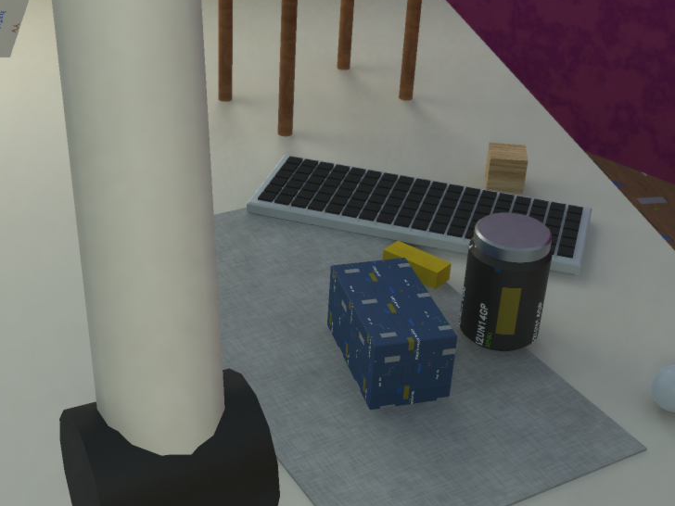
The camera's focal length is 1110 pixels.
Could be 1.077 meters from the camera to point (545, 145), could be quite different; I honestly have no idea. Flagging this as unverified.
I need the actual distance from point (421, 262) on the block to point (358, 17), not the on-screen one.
About 0.796 meters.
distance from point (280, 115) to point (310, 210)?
About 0.228 meters.
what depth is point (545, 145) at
About 1.41 meters.
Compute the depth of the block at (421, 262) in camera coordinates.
About 1.104 meters.
